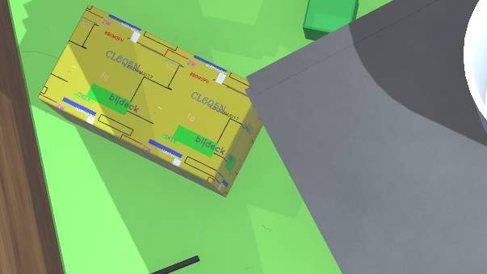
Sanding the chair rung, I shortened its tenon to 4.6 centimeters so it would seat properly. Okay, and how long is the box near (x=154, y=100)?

14.8 centimeters.

